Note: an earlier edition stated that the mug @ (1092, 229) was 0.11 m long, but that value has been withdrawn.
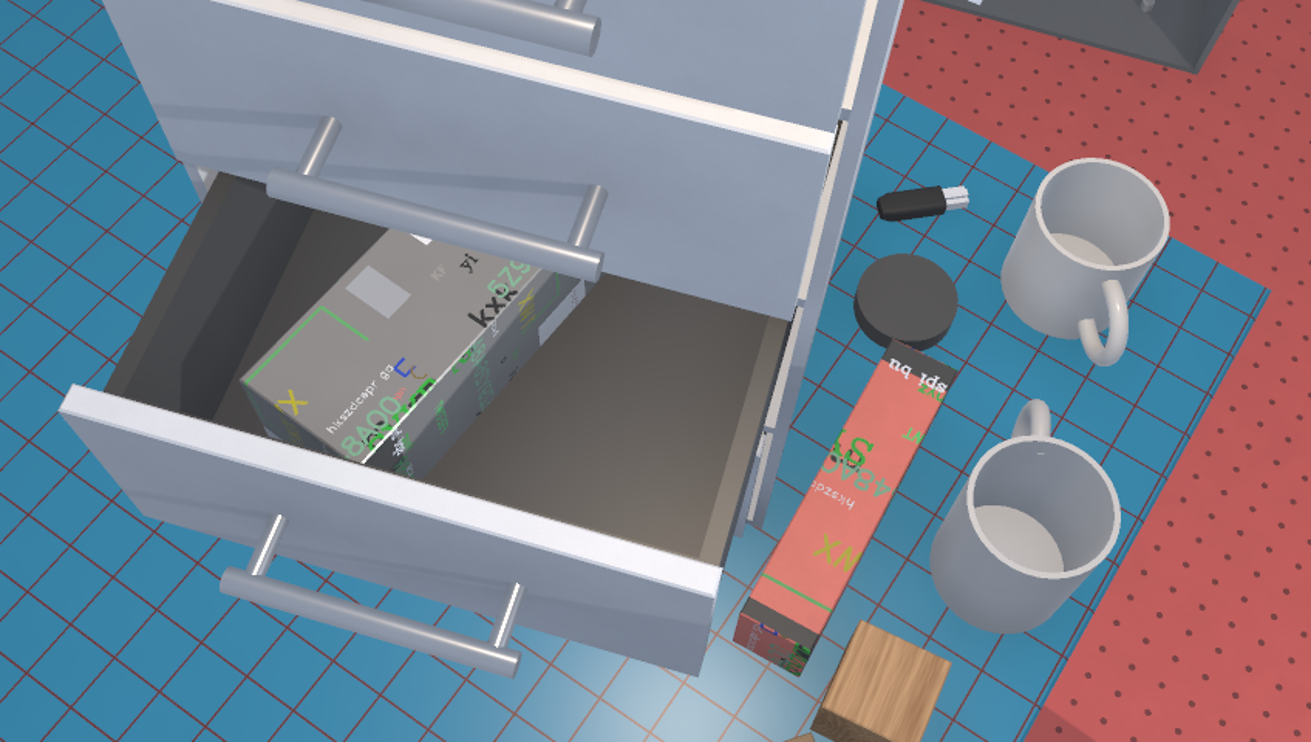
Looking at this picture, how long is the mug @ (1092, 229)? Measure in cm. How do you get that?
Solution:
Depth: about 80.1 cm
Edges: (1050, 334), (1128, 167)
Size in the image = sqrt((1128 - 1050)^2 + (334 - 167)^2) = 184 px
Focal length: about 1400 px
Physical size = depth * size in the image / focal length = 80.1 * 184 / 1400 = 10.5 cm
